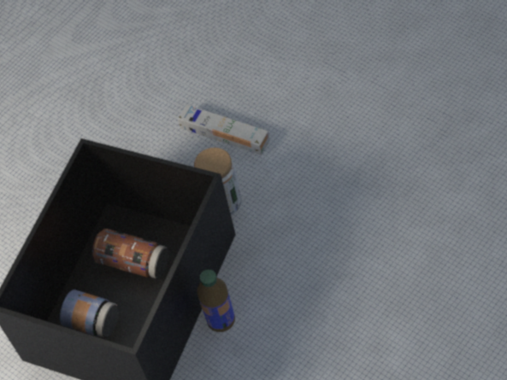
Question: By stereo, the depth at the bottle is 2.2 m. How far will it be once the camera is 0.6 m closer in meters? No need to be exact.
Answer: 1.6 m.

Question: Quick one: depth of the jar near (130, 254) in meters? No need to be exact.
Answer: Around 2.3 m.

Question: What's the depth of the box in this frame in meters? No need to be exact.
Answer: Around 2.5 m.

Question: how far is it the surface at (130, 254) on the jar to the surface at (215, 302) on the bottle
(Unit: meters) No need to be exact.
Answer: Around 0.2 m.

